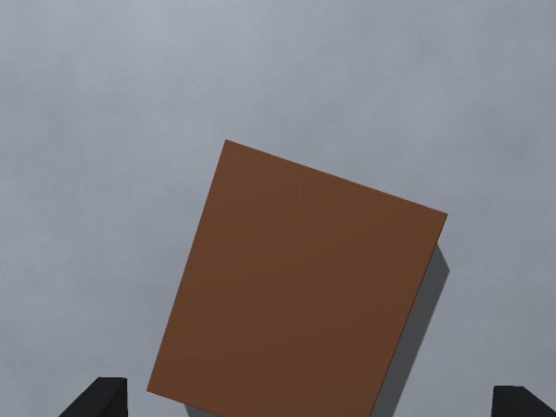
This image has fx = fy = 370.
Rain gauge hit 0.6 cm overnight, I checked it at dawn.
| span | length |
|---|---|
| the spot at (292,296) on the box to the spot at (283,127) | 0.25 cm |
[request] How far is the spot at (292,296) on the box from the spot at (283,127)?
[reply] About 8.1 cm, going by the photo. Is 0.25 cm a typo?
